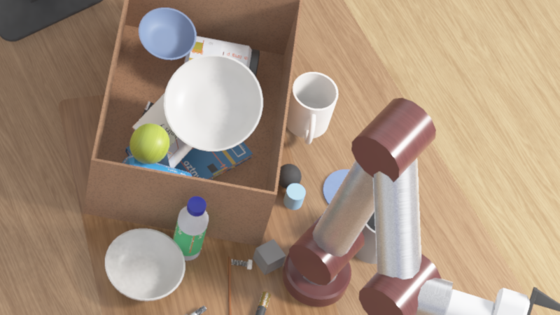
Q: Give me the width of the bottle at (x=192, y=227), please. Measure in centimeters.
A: Something like 5cm.
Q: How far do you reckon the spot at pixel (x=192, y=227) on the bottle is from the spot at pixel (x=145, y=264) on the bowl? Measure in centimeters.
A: It comes to 12cm.
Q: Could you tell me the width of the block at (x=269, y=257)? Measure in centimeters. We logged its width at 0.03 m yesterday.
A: 3cm wide.
